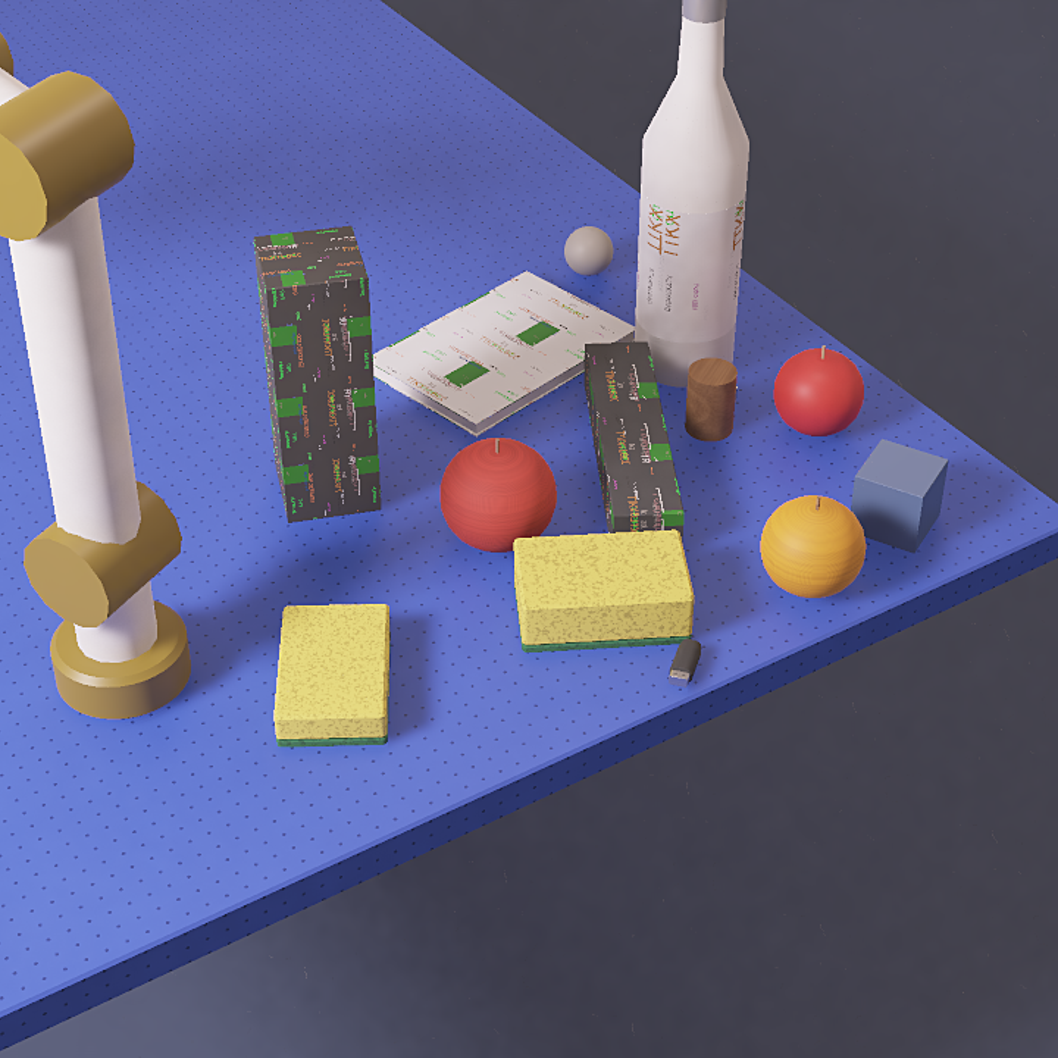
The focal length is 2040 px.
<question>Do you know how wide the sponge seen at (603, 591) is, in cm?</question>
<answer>8</answer>
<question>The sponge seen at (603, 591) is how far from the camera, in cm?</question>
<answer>129</answer>
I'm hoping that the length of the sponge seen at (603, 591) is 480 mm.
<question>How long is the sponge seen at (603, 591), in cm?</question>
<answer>11</answer>
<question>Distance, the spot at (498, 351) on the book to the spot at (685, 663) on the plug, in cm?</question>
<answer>37</answer>
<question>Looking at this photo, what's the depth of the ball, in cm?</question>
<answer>163</answer>
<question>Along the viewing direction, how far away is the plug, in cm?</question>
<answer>128</answer>
